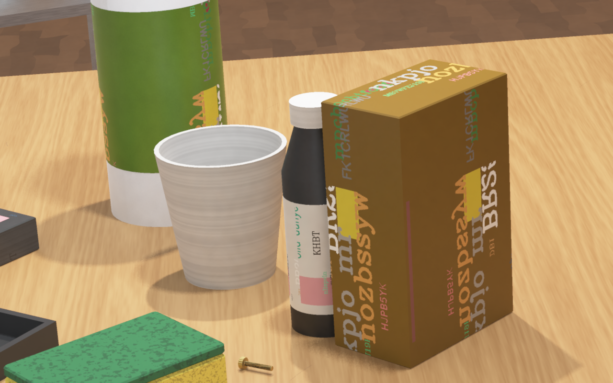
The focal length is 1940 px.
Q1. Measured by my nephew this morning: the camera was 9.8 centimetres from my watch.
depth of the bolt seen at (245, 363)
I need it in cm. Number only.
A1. 112.5

